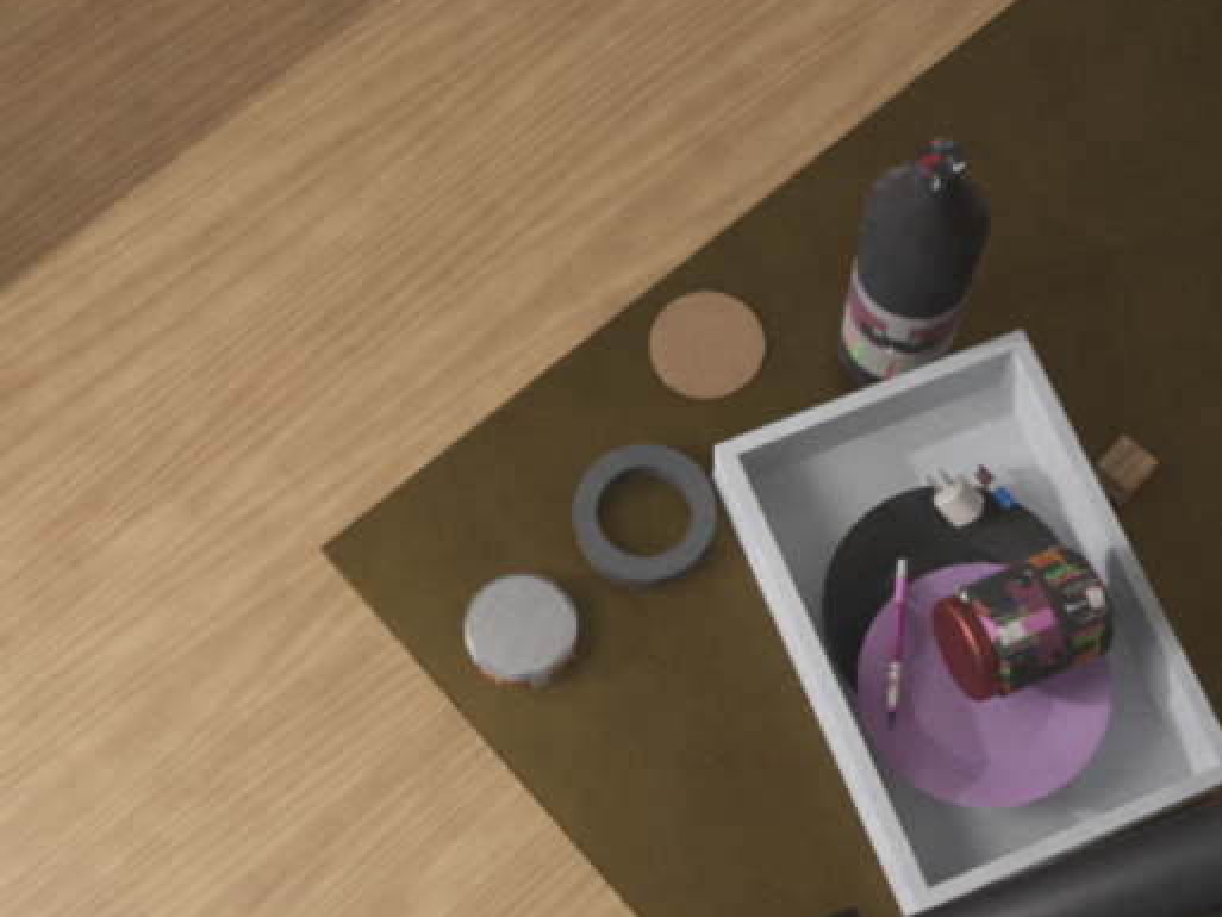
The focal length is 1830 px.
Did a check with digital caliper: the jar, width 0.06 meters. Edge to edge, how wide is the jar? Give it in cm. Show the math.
Actual size ≈ 6.0 cm (as stated)
So the width is 6.0 cm.
